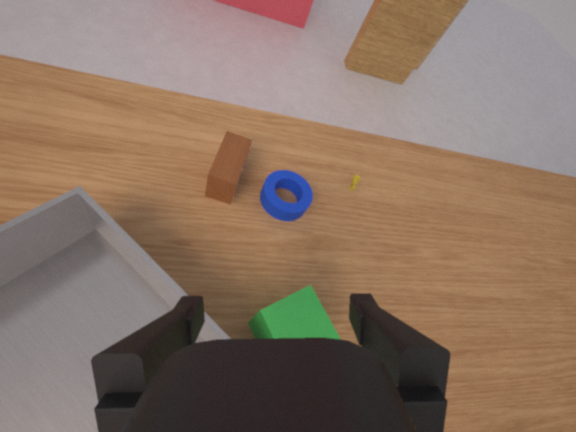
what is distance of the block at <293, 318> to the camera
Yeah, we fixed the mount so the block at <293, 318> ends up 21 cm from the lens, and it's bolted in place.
21 cm
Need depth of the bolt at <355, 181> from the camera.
35.5 cm
